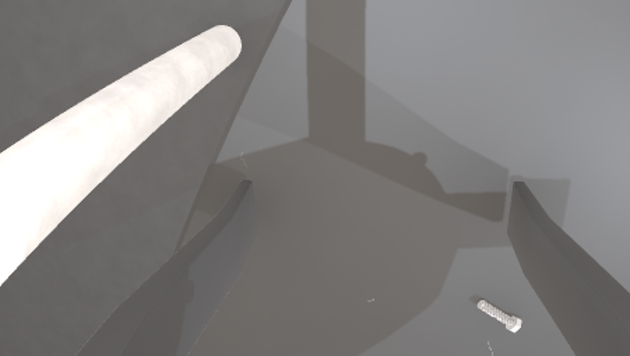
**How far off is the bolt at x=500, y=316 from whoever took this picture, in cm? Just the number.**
19.3

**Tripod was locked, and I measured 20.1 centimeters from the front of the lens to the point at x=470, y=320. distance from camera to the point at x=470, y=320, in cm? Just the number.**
20.1

